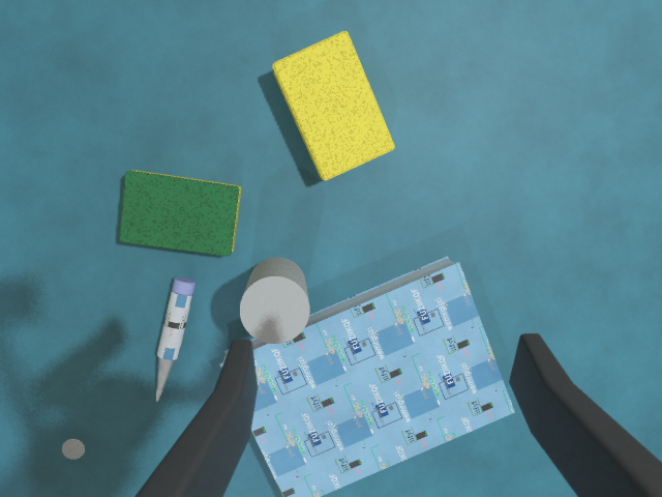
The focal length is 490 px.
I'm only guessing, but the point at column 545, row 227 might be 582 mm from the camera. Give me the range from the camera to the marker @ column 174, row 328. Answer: ~424 mm
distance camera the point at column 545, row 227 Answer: ~458 mm
